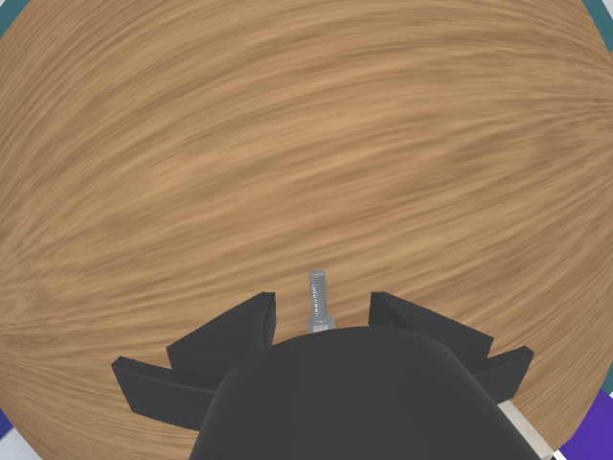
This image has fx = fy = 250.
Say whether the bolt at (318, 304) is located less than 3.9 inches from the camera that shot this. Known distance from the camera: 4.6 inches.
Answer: No.
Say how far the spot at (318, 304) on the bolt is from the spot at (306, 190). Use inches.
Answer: 2.2 inches.
